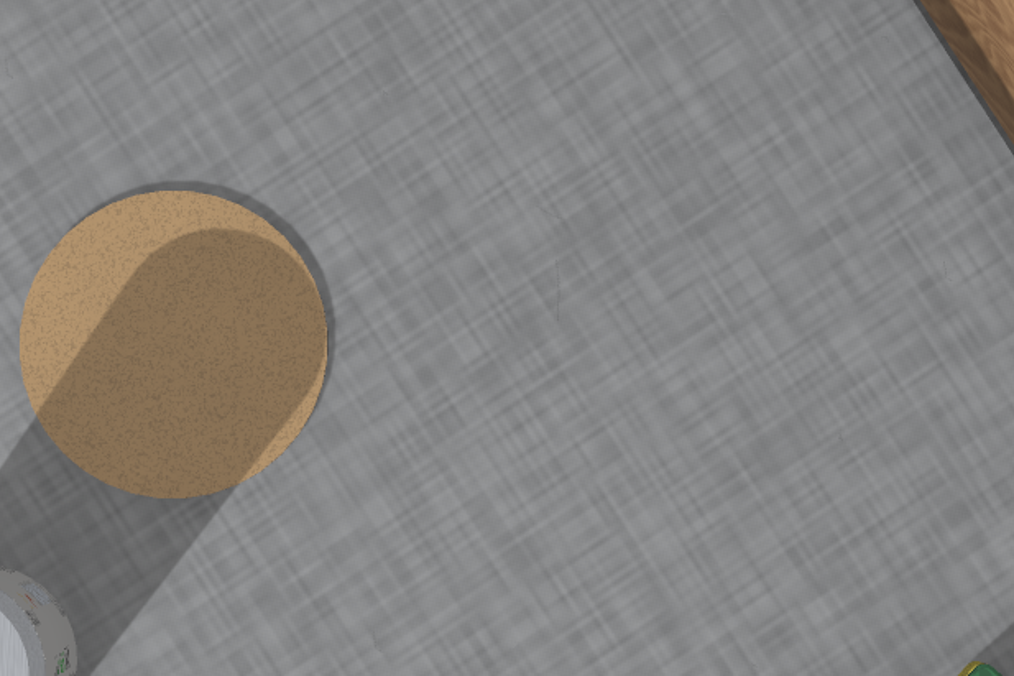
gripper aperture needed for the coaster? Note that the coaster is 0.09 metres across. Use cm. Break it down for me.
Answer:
Real size ≈ 9.0 cm (as stated)
So the width is 9.0 cm.
